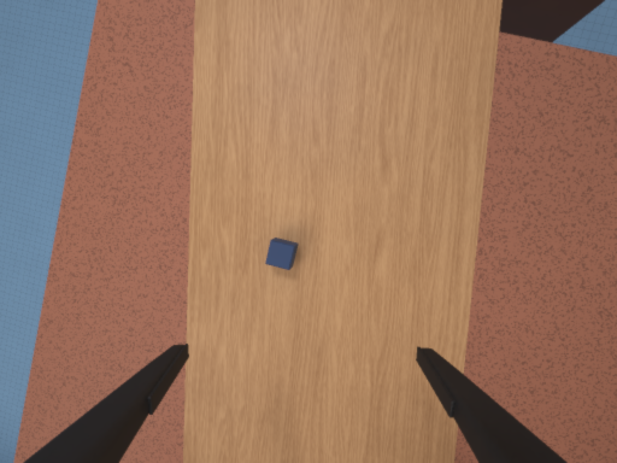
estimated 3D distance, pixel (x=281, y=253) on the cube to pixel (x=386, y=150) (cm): 13
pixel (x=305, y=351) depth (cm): 28
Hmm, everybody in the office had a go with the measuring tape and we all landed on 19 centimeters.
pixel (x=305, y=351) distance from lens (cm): 19
